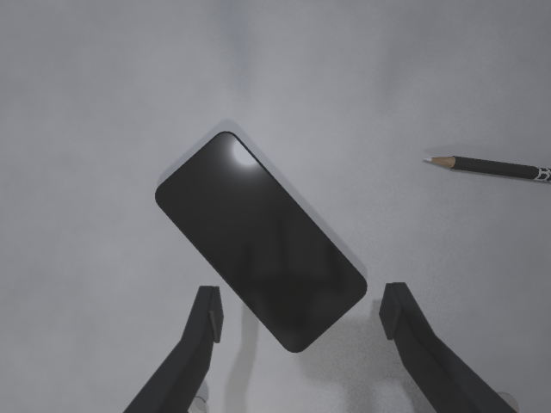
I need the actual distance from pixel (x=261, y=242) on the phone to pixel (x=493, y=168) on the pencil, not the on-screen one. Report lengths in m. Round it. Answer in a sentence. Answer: That's roughly 0.18 metres.
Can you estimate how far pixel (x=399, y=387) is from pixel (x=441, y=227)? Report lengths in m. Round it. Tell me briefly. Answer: Approximately 0.12 metres.
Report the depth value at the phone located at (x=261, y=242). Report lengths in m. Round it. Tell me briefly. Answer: Looks like 0.23 metres.
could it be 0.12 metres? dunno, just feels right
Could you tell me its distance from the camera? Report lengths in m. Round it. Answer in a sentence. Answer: The phone located at (x=261, y=242) sits about 0.23 metres away.
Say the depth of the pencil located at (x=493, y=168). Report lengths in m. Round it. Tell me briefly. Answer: Estimated at 0.23 metres.
